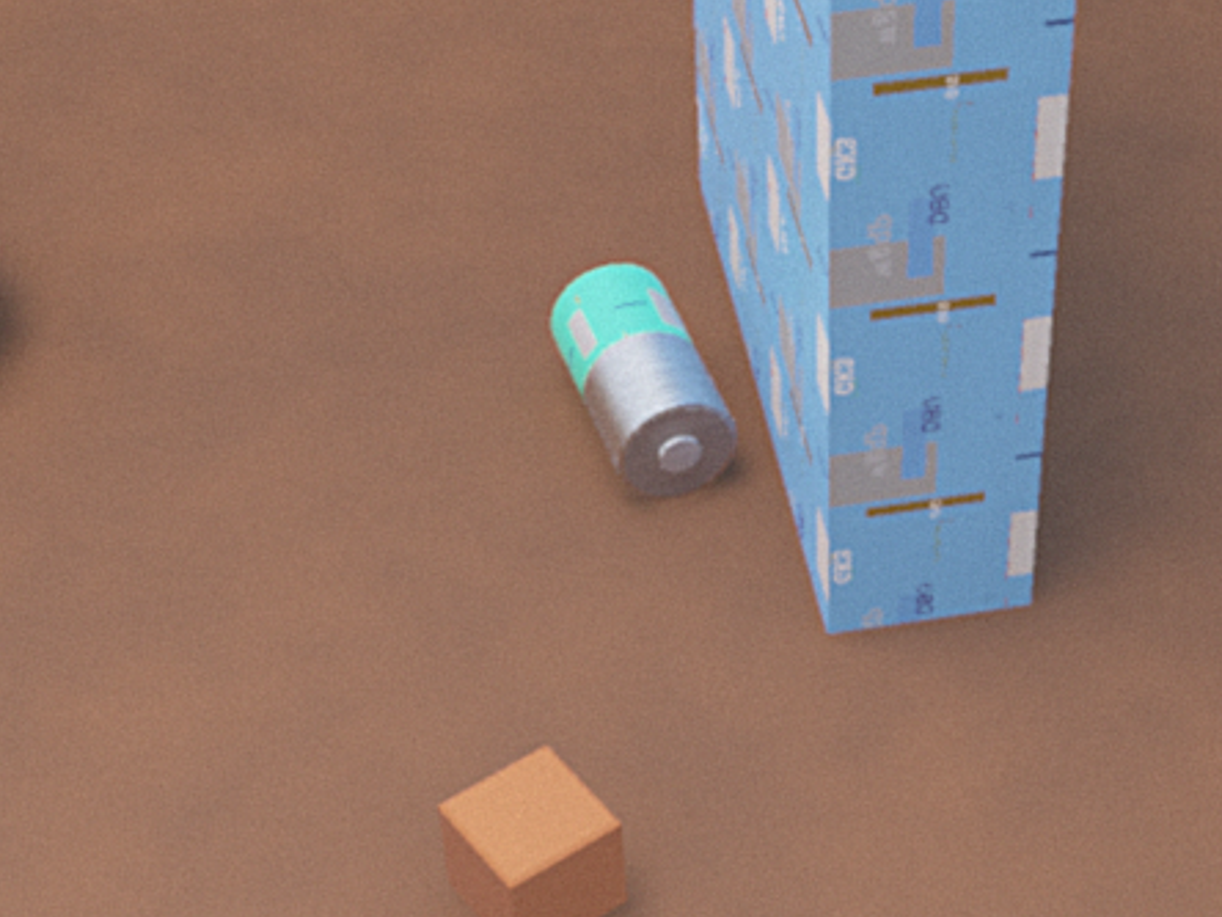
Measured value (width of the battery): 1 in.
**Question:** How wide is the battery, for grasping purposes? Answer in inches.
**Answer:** 1 in

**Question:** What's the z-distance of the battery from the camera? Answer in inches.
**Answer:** roughly 22.9 in

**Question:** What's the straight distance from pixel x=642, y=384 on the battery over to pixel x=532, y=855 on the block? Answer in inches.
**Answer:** roughly 4.9 in

